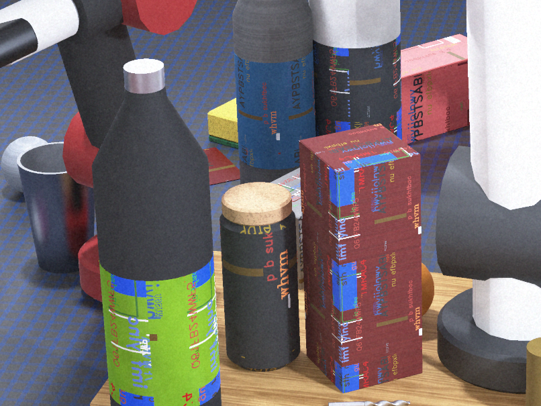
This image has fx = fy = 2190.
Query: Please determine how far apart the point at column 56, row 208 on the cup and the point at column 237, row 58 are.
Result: 0.24 metres.
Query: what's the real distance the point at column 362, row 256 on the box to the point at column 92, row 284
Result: 0.31 metres.
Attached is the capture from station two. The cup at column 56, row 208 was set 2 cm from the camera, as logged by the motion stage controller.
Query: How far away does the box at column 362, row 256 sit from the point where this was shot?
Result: 1.75 metres.
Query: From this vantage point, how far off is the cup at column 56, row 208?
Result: I think there's been a mix-up: it looks like 1.98 metres, not 2 cm.
